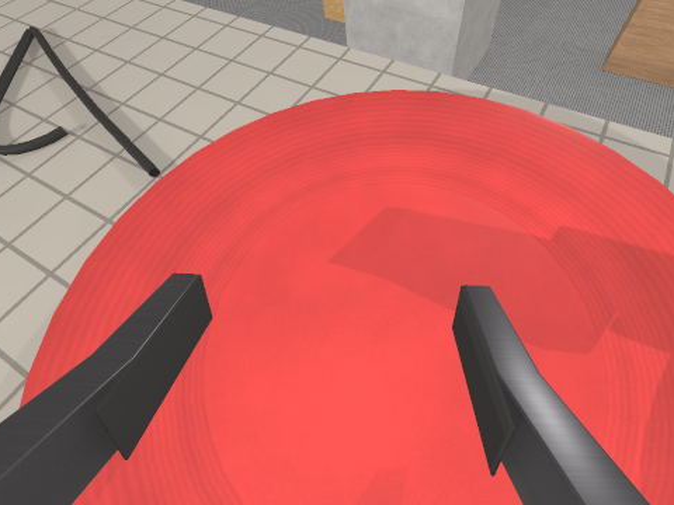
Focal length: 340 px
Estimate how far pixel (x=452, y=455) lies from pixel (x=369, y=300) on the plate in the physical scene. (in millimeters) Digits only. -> 55
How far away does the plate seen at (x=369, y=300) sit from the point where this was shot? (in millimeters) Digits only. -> 128
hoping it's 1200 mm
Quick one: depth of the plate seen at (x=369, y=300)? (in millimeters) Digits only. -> 128
